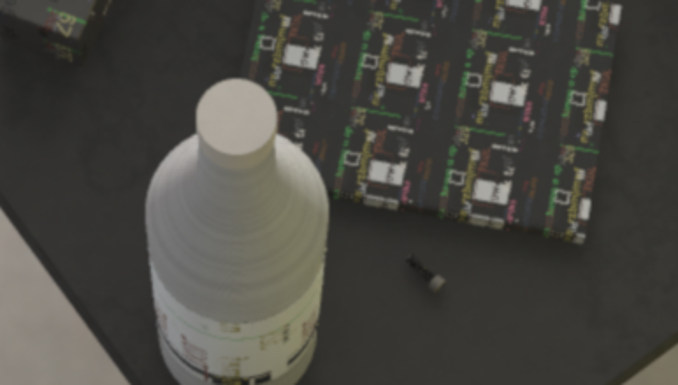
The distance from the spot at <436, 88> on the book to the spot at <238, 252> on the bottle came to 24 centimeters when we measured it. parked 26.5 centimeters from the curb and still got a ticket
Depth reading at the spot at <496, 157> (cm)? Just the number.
115.1
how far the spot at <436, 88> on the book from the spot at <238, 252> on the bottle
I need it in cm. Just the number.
24
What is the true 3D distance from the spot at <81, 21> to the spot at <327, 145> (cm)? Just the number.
12
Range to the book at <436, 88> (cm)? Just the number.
116
